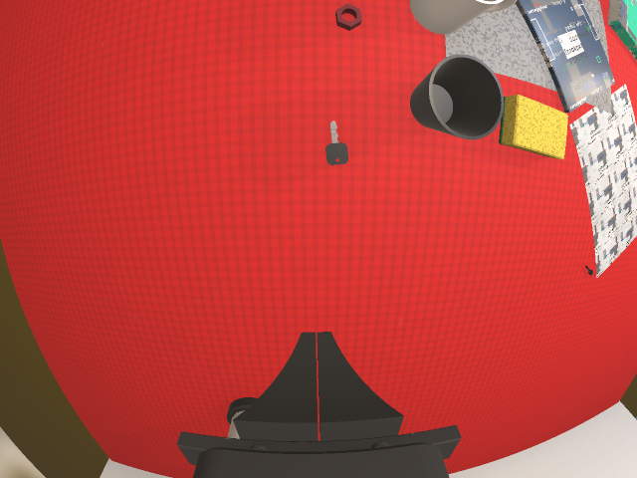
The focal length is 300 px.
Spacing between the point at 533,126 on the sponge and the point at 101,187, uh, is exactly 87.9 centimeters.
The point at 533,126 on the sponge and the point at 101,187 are 87.9 centimeters apart.
